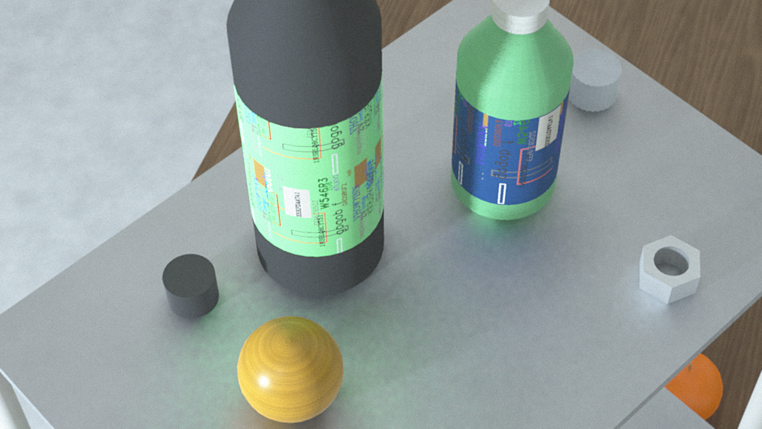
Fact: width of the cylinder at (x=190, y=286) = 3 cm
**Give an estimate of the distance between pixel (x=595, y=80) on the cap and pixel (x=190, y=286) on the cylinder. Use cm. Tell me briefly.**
Straight line: 30 cm.

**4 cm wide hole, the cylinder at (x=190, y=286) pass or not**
Yes.

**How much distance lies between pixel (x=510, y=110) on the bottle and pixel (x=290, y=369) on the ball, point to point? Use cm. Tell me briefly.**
19 cm

